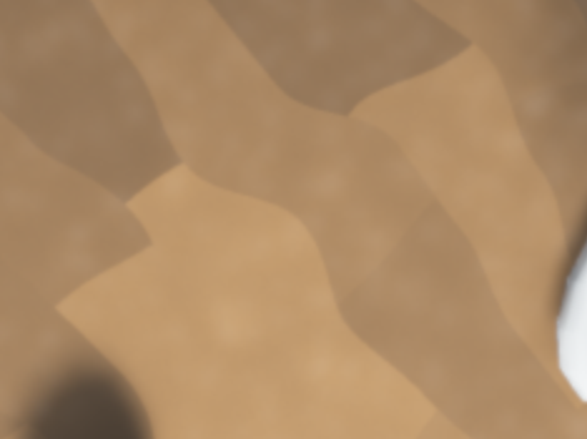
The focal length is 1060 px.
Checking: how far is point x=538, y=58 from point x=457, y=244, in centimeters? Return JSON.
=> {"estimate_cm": 2.9}
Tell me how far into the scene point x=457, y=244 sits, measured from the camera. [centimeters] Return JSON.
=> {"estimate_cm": 15.8}
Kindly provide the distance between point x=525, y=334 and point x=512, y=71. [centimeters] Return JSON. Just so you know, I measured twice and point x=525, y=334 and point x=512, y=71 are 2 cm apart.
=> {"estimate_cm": 2}
